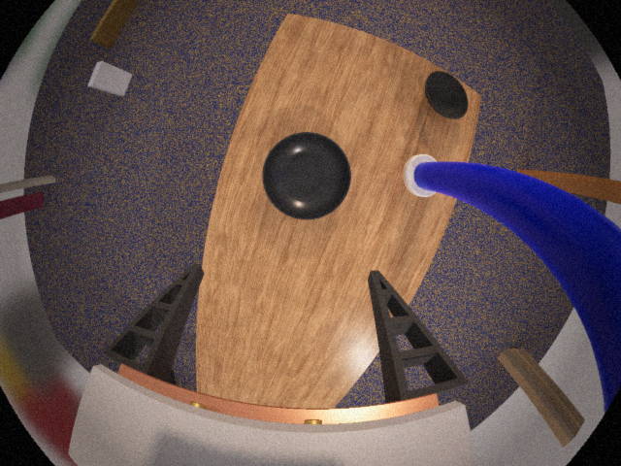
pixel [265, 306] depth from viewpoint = 19.3 inches
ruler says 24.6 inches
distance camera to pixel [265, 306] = 24.6 inches
